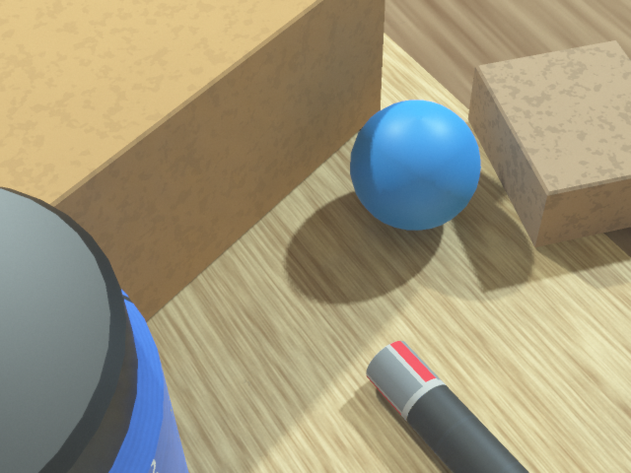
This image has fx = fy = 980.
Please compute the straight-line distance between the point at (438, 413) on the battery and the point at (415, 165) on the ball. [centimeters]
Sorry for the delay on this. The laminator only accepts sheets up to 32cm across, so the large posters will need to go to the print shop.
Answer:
7.2cm
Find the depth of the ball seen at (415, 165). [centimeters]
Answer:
27.9cm
